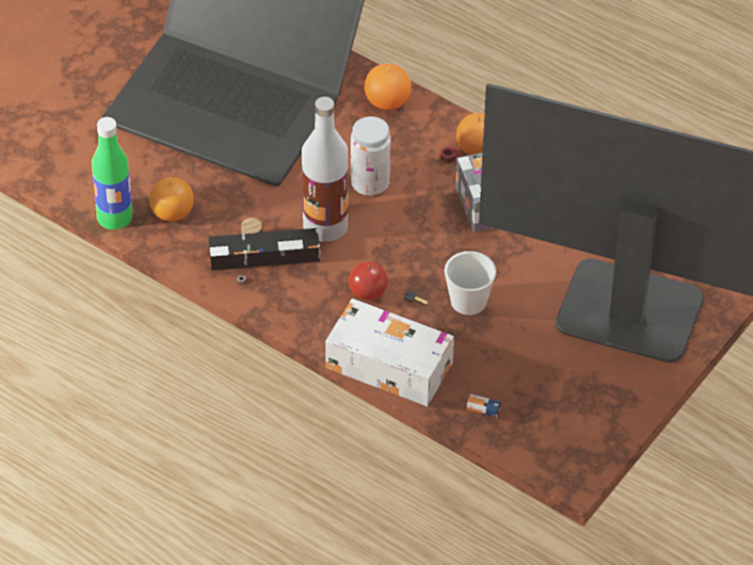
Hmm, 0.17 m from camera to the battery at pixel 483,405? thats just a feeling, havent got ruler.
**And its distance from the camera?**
4.86 m.

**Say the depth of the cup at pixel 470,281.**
5.04 m.

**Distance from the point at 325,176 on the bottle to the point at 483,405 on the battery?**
0.47 m.

